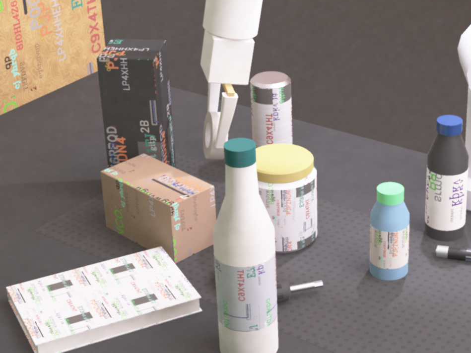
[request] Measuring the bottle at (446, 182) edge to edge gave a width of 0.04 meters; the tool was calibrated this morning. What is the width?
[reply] 0.04 meters
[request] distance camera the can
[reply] 1.2 meters
